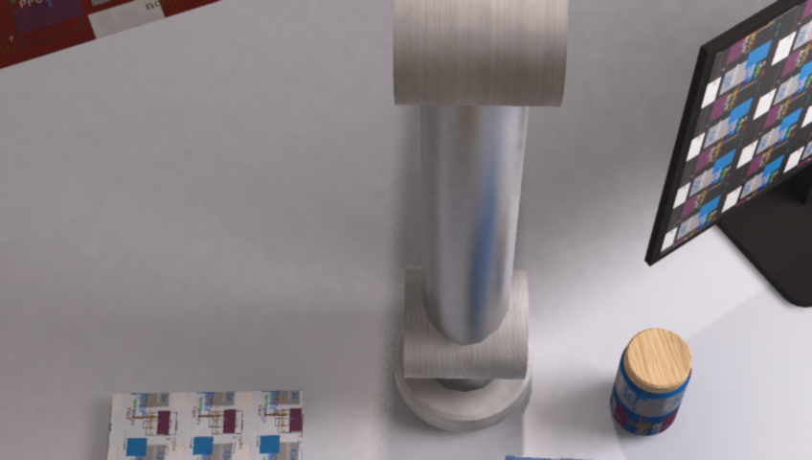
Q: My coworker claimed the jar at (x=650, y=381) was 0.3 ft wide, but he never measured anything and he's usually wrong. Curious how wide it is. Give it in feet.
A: about 0.2 ft
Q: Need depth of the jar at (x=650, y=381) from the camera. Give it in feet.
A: about 4.2 ft
